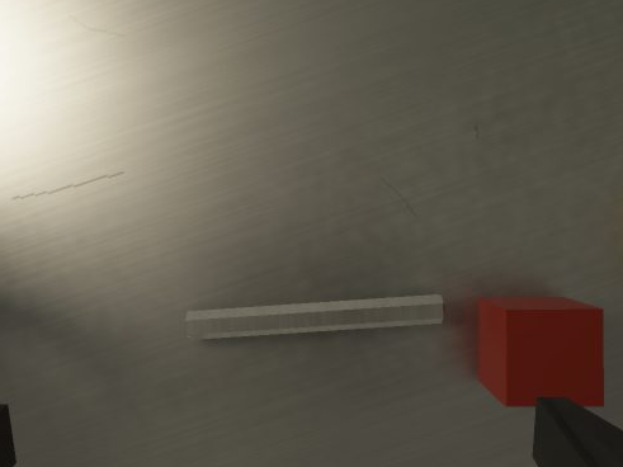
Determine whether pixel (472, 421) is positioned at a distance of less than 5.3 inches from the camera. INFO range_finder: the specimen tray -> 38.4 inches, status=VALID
No.
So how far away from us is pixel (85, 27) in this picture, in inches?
8
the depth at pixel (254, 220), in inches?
8.1
